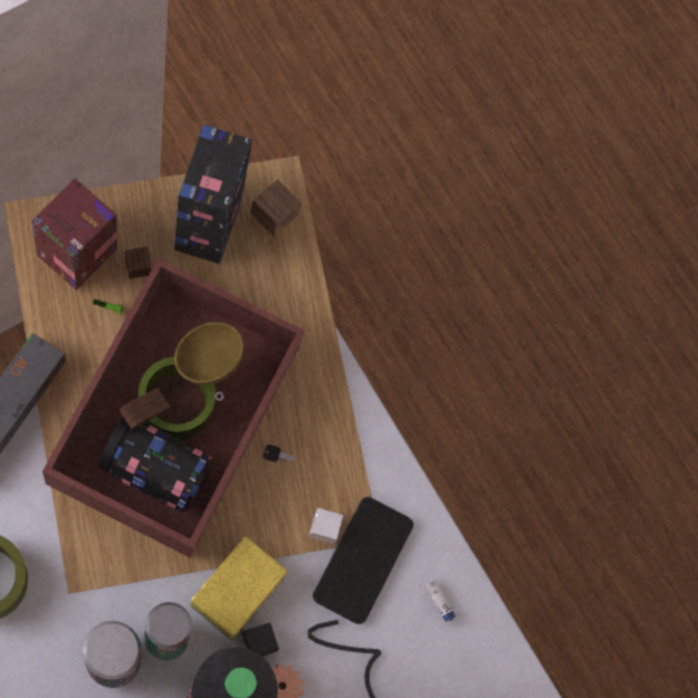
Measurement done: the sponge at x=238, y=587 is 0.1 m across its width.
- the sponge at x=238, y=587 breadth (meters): 0.1
